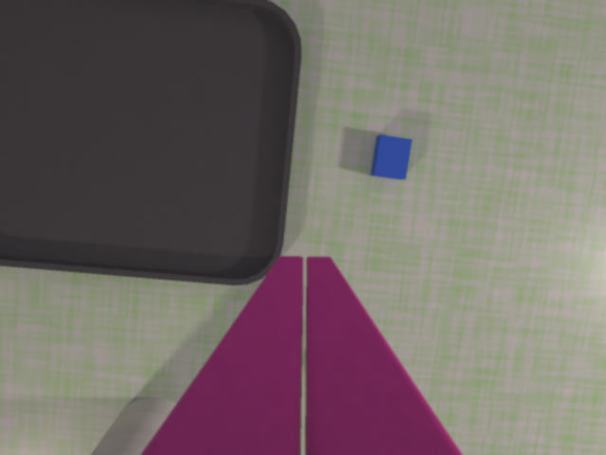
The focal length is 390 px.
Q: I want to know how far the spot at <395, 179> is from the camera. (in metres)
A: 0.309
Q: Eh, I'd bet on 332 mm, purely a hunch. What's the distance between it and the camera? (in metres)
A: 0.309
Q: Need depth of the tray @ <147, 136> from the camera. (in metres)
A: 0.292
